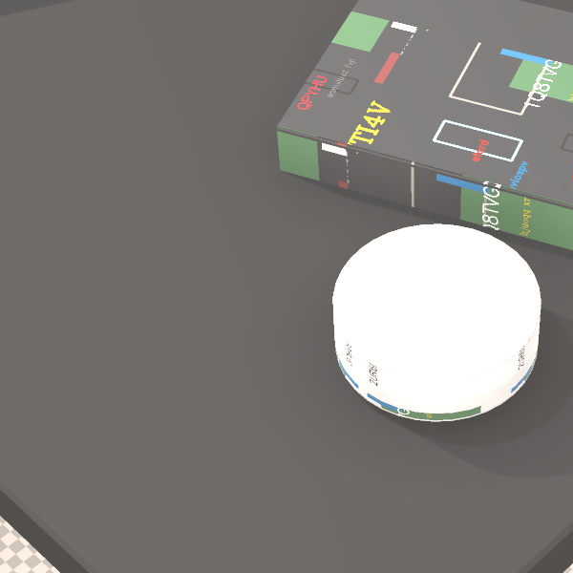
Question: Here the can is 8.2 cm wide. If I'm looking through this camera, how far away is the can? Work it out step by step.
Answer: Actual size = 8.2 cm (your figure)
Opposite edges: (334, 323), (539, 323)
Size in pixels = 539 - 334 = 205 px
Focal length ≈ 1750 px
Depth = focal length × actual size / size in pixels = 1750 × 8.2 / 205 = 70.0 cm
